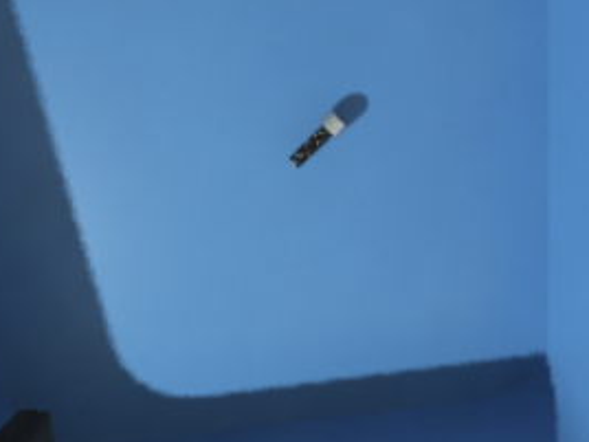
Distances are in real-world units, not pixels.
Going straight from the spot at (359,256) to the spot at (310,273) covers 21 millimeters.
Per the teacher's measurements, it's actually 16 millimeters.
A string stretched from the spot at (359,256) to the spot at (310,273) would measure 16 millimeters.
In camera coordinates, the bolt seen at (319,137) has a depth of 164 millimeters.
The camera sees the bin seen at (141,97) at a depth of 166 millimeters.
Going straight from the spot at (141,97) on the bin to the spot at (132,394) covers 100 millimeters.
